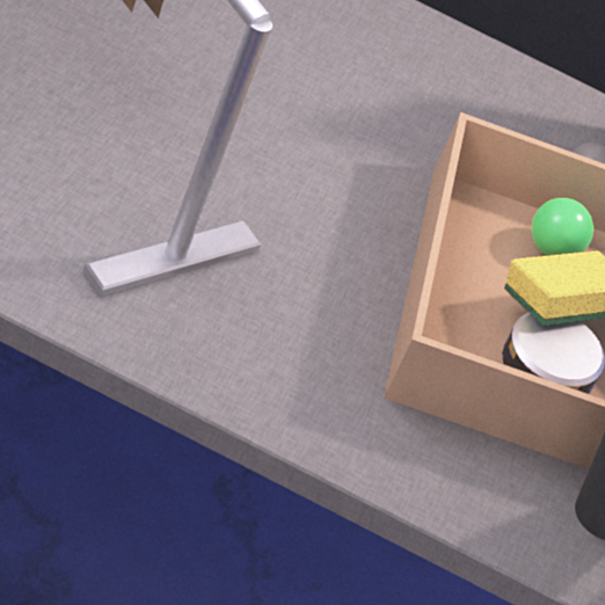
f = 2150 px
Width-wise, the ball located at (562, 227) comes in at 0.05 meters.
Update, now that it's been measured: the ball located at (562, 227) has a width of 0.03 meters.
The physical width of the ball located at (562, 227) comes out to 0.03 meters.
